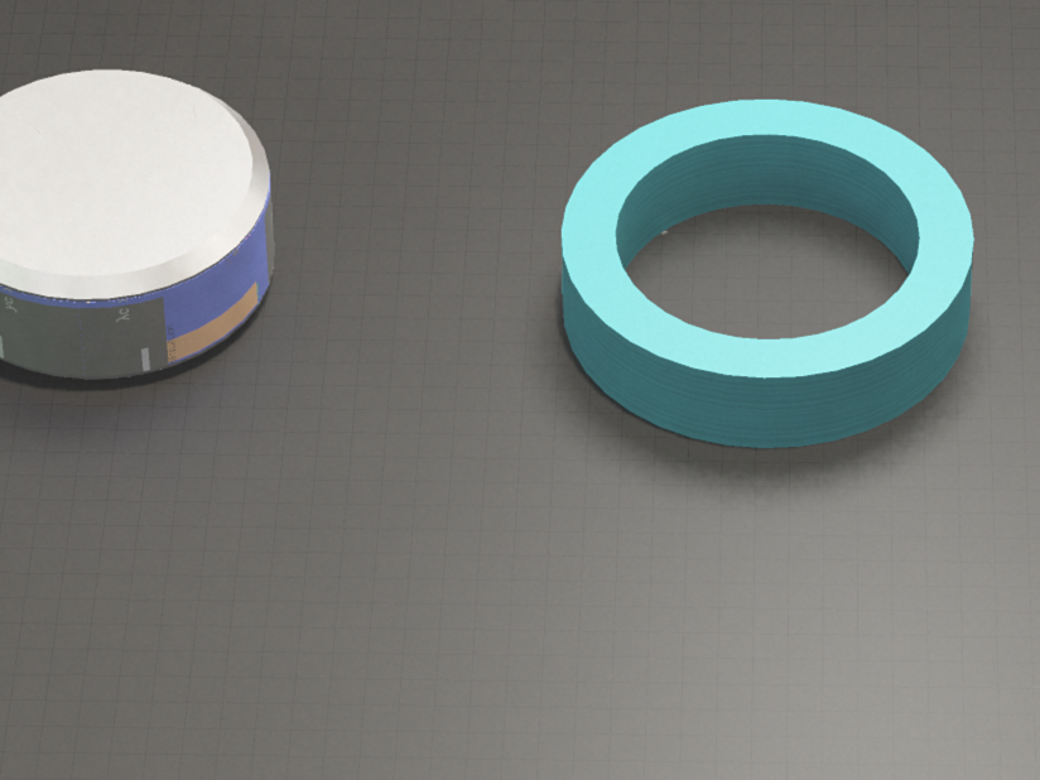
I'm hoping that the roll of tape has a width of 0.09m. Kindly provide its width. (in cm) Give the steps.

Distance from the camera ≈ 143.7 cm
Opposite edges: (562, 273), (971, 273)
Size in the image = 971 - 562 = 409 px
Focal length ≈ 5810 px
Real size = distance from the camera · size in the image / focal length = 143.7 · 409 / 5810 = 10.1 cm
